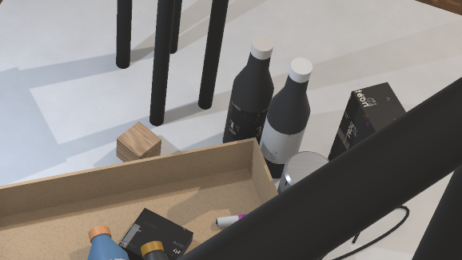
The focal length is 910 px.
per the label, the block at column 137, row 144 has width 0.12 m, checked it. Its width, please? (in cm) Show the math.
Real size ≈ 12.0 cm (from the question)
So the width is 12.0 cm.
